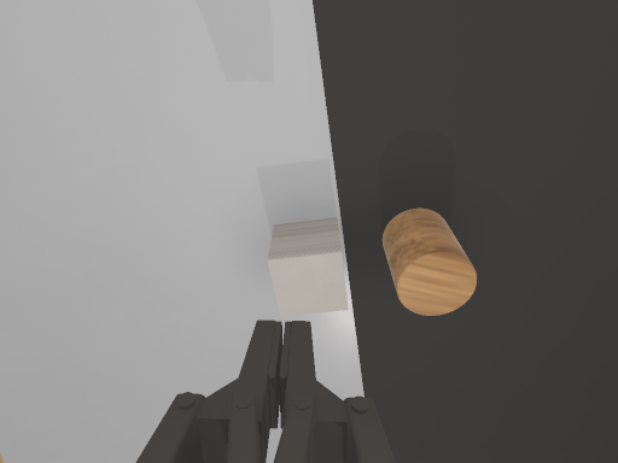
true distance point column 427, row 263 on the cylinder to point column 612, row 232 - 0.12 m
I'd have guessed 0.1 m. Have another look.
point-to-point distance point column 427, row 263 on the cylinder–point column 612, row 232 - 0.12 m
